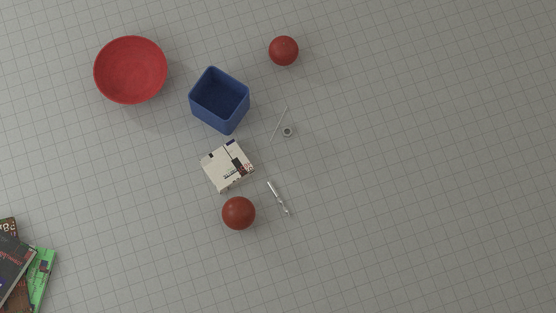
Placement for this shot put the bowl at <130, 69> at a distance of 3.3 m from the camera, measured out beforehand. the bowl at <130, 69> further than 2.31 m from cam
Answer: Yep.
